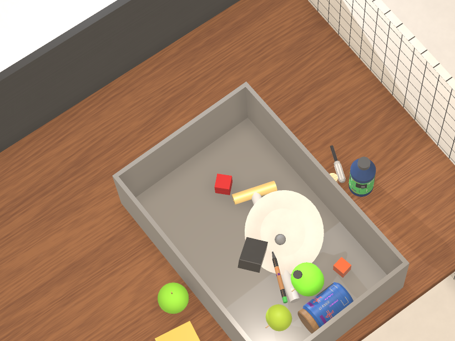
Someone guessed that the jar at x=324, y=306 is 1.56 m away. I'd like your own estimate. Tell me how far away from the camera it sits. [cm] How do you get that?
Real size: about 12.6 cm
Opposite edges: (303, 323), (346, 289)
Size in pixels = sqrt((346 - 303)^2 + (323 - 289)^2) = 55 px
Focal length: about 1210 px
Distance = focal length * real size / size in pixels = 1210 * 12.6 / 55 = 277.2 cm
